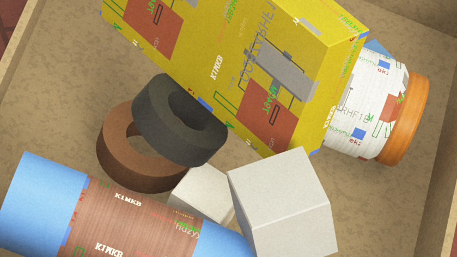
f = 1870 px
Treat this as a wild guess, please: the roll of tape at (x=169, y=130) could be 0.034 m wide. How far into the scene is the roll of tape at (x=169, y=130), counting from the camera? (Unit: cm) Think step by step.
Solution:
True span: about 6.0 cm
Endpoints: (139, 92), (211, 156)
Apparent span = sqrt((211 - 139)^2 + (156 - 92)^2) = 96 px
Depth = focal length * true span / apparent span = 1870 * 6.0 / 96 = 116.9 cm
